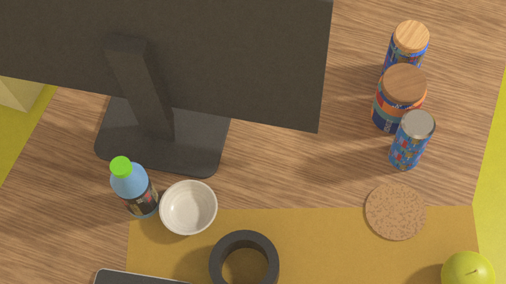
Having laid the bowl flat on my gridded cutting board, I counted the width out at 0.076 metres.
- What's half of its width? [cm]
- 3.8cm
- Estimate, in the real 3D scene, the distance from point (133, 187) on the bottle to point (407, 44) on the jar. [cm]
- 39.1cm
